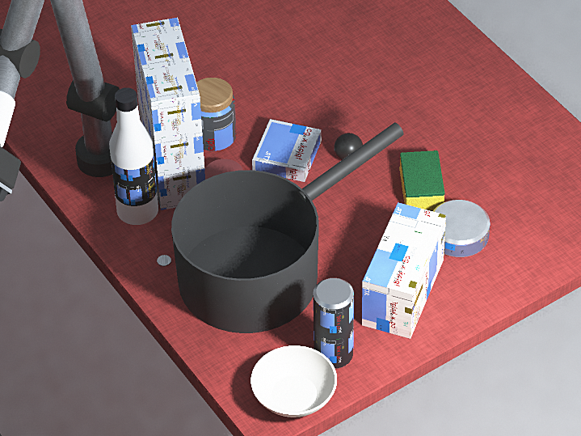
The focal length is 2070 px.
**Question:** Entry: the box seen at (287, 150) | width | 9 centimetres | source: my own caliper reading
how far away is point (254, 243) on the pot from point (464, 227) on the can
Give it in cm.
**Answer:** Between point (464, 227) on the can and point (254, 243) on the pot, the distance is 32 centimetres.

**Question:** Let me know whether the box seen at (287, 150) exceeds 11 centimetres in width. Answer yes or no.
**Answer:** no

